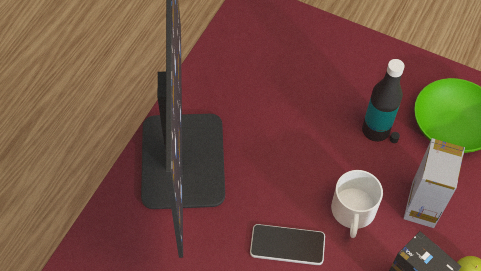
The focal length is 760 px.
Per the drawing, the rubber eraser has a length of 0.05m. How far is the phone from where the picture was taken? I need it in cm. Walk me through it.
Real size ≈ 14.2 cm
Opposite edges: (251, 240), (324, 248)
Size in pixels = √((324 - 251)² + (248 - 240)²) = 73 px
Distance = focal length · real size / size in pixels = 760 · 14.2 / 73 = 147.8 cm
